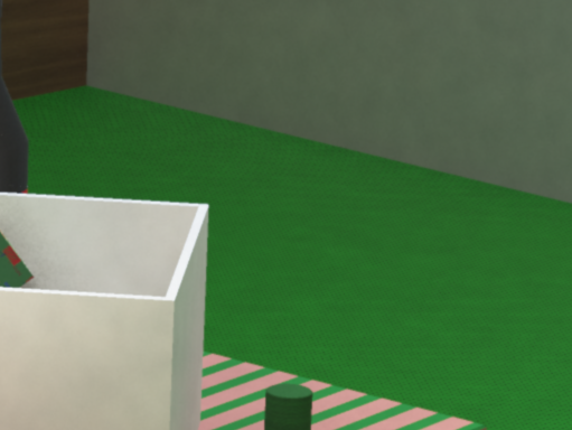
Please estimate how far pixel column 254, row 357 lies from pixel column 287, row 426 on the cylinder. 2.54 meters
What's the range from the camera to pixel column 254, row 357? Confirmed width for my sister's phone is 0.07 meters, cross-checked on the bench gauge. 5.19 meters
